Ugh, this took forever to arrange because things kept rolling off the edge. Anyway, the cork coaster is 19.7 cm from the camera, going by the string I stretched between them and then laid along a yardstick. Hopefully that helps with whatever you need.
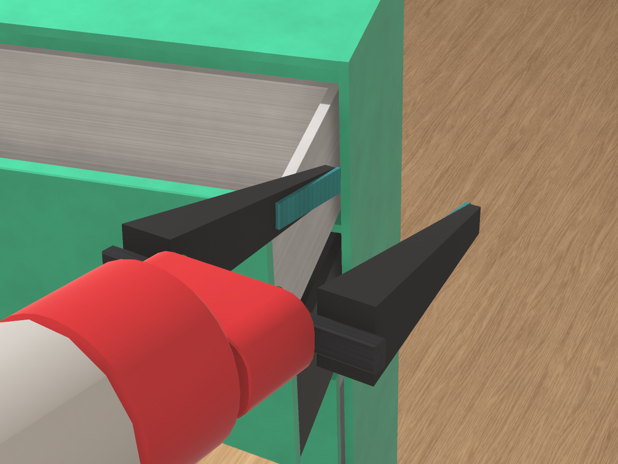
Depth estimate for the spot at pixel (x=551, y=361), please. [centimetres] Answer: 181.1 cm.
